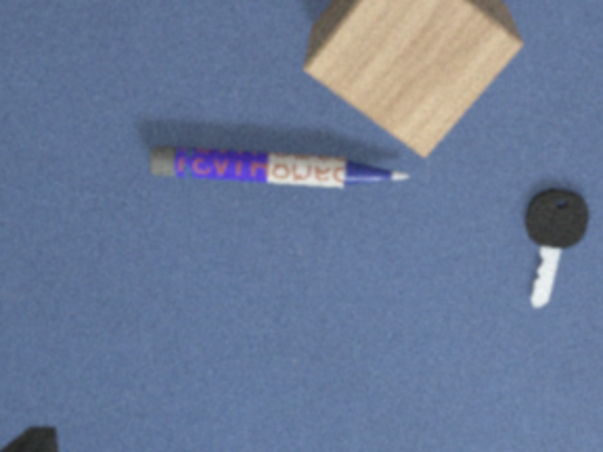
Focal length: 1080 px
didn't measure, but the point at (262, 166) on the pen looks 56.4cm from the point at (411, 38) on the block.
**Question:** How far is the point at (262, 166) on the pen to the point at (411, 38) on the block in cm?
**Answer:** 8.7

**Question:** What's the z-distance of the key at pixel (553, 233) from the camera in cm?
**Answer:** 40.1

